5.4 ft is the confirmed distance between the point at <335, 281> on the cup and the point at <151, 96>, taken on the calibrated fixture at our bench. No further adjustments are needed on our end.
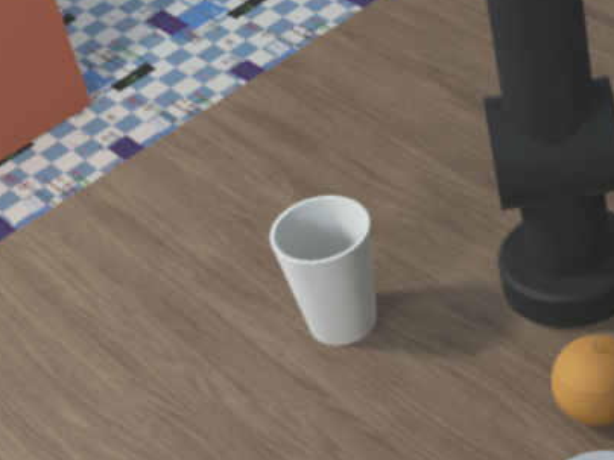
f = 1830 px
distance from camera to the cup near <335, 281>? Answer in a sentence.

In camera coordinates, the cup near <335, 281> has a depth of 5 ft.

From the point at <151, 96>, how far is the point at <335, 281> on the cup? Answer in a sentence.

The 3D distance between the point at <335, 281> on the cup and the point at <151, 96> comes to 5.4 ft.

